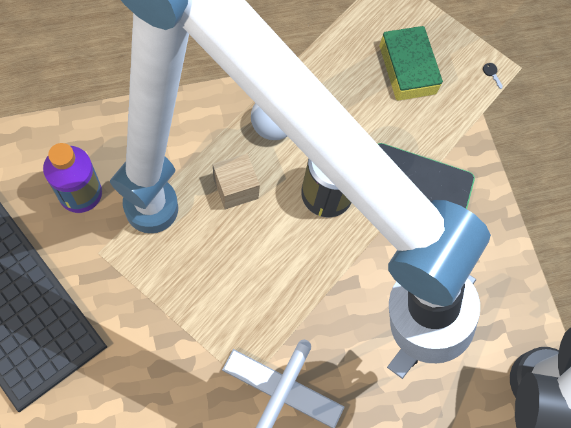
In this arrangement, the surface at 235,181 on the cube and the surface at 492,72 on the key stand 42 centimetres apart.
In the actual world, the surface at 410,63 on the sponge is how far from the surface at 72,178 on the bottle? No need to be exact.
48 centimetres
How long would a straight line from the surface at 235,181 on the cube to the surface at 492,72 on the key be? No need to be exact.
42 centimetres
